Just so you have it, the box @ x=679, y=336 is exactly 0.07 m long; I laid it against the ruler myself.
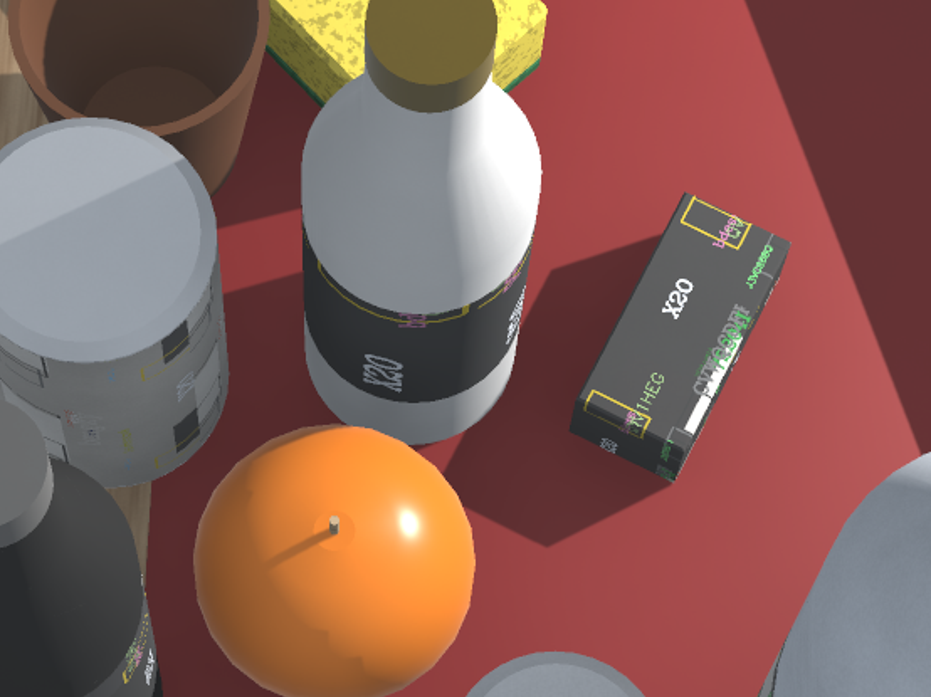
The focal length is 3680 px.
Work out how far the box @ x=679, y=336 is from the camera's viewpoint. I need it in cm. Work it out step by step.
True size: about 7.0 cm (given)
Edge pixels: (618, 454), (739, 217)
Size in the image = sqrt((739 - 618)^2 + (454 - 217)^2) = 266 px
Depth = focal length * true size / size in the image = 3680 * 7.0 / 266 = 96.8 cm
